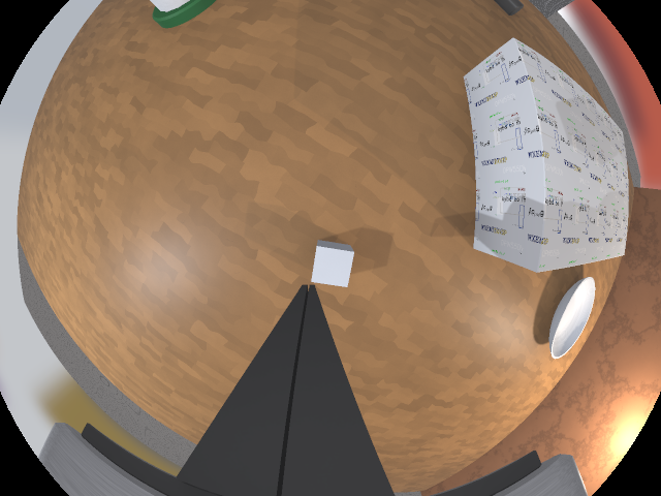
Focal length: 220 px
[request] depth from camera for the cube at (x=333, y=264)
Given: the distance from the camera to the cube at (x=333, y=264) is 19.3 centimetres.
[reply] 19.3 centimetres
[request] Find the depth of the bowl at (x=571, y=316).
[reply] 25.8 centimetres
